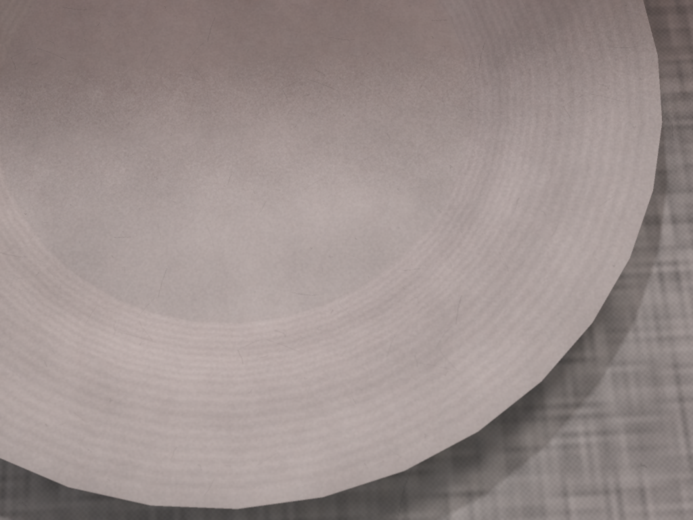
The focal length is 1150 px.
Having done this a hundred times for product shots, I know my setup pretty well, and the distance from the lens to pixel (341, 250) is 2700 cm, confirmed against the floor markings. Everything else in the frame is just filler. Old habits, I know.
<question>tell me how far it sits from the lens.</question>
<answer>About 28.9 cm, going by the photo. Is 2700 cm a typo?</answer>
